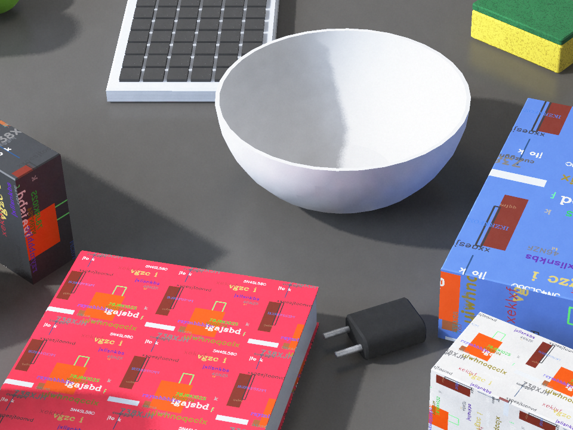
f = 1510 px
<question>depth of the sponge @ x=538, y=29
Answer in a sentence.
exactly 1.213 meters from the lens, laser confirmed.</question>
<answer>Along the camera's viewing axis, the sponge @ x=538, y=29 is 1.213 meters out.</answer>
